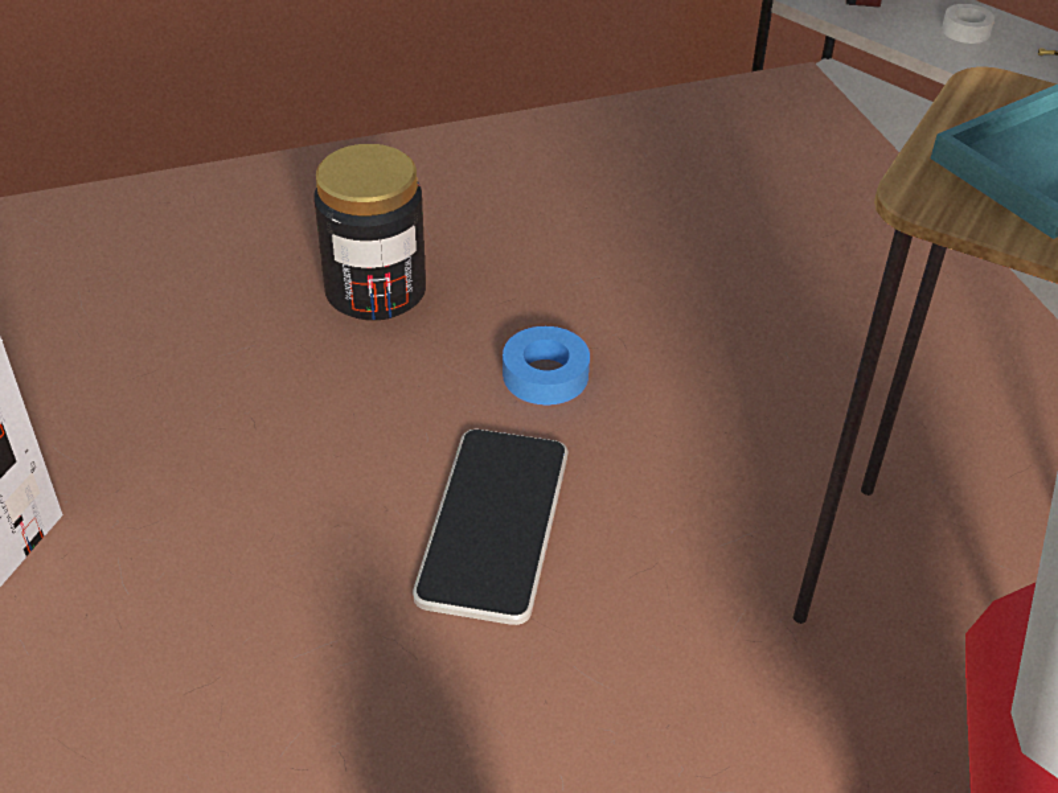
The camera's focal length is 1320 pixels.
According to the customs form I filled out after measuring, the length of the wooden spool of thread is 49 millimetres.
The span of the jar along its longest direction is 125 millimetres.
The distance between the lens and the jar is 896 millimetres.
